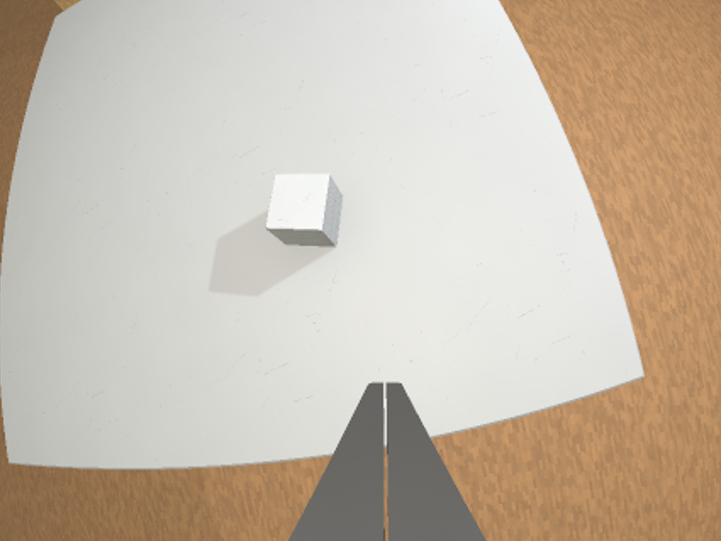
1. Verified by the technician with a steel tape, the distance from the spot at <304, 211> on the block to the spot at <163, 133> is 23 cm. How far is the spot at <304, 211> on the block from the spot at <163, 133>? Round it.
23 cm
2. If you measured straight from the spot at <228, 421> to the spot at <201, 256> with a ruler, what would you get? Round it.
15 cm
